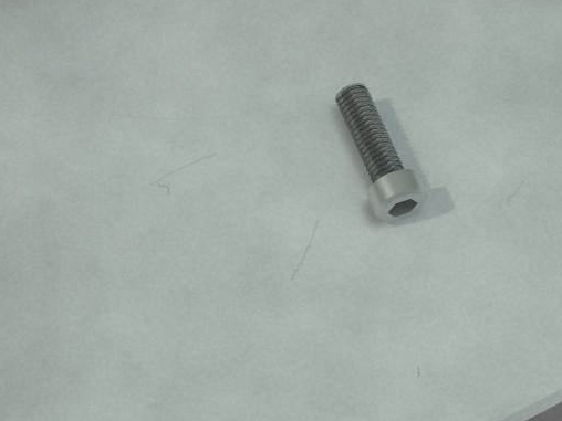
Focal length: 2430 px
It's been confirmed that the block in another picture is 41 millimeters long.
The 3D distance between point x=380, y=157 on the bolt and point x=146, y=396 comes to 75 millimeters.
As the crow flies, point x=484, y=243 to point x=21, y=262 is 103 millimeters.
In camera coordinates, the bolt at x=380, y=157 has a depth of 542 millimeters.
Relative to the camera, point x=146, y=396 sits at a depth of 524 millimeters.
